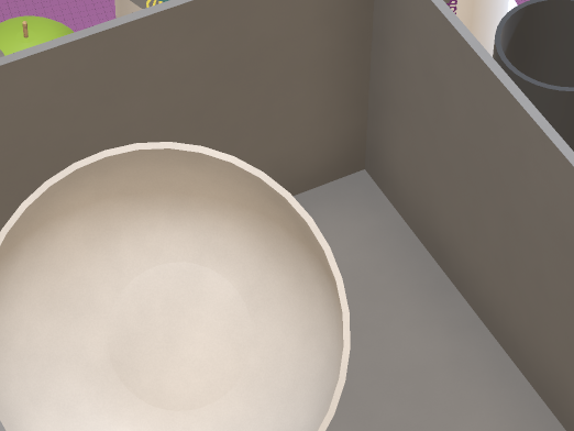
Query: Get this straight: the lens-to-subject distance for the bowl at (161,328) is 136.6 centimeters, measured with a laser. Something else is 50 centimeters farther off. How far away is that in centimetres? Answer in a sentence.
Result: Going by the figure you gave, it's 186.6 centimeters.
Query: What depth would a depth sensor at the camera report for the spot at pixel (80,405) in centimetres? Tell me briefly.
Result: 136.3 centimeters from the camera.
